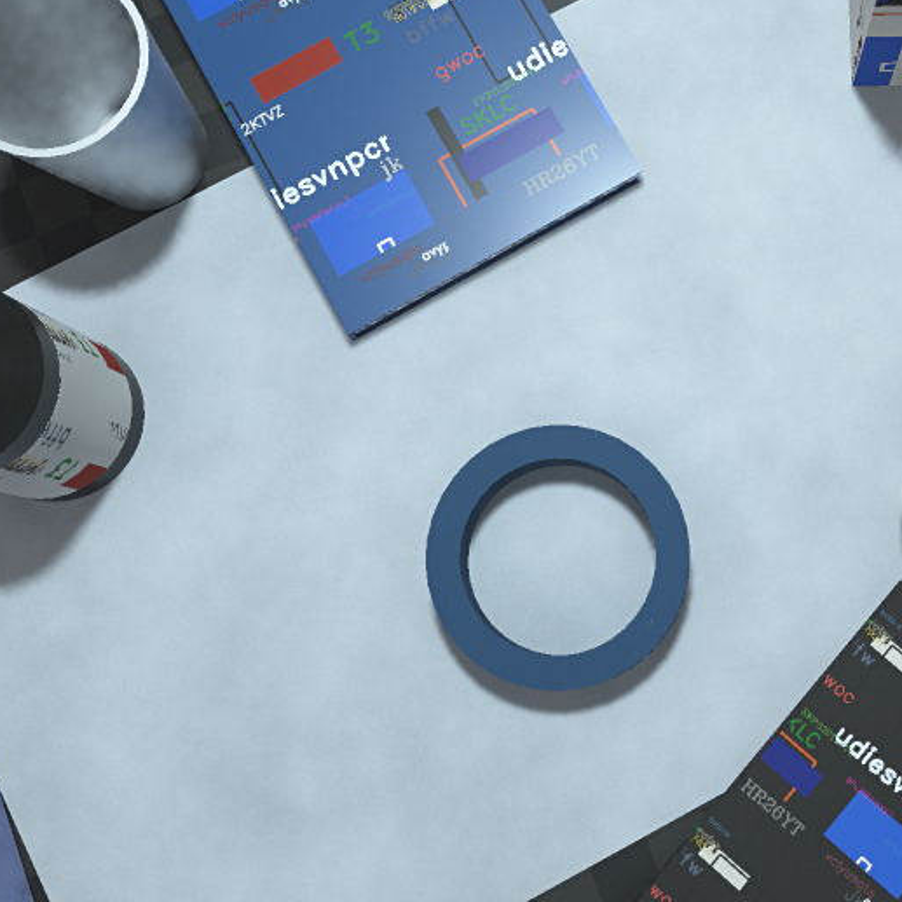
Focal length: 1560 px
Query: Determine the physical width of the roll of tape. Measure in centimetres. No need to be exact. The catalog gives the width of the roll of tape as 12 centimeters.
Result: 12 centimeters.
